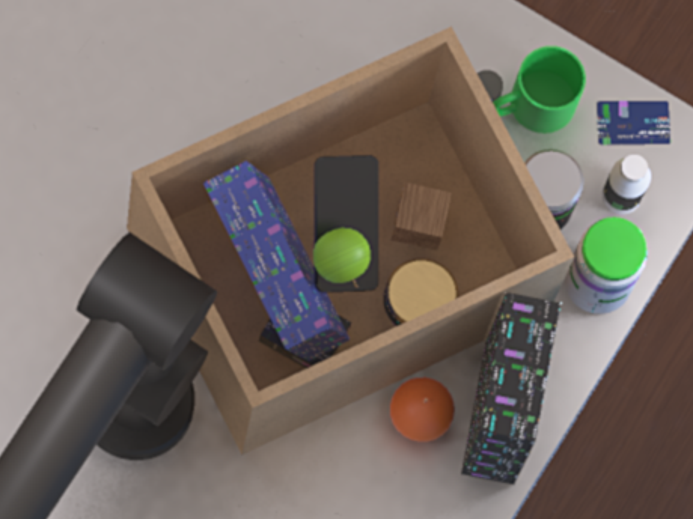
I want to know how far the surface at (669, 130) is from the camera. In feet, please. 16.8
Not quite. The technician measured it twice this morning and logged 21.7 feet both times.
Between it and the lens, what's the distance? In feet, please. 21.7
